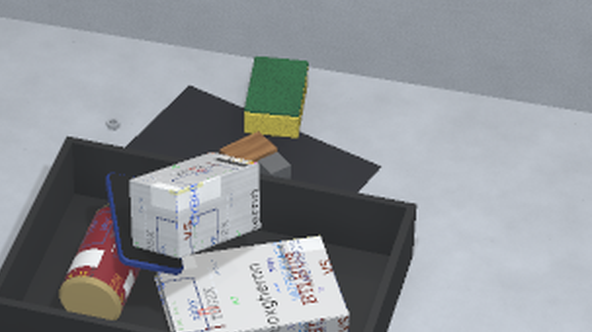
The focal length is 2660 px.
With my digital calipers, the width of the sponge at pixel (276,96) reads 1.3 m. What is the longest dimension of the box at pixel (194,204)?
0.14 m, roughly.
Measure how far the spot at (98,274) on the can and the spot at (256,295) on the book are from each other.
Close to 0.17 m.
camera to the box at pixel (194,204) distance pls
The box at pixel (194,204) sits about 2.64 m away.
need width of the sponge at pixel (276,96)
About 0.06 m, going by the photo. Is 1.3 m a typo?
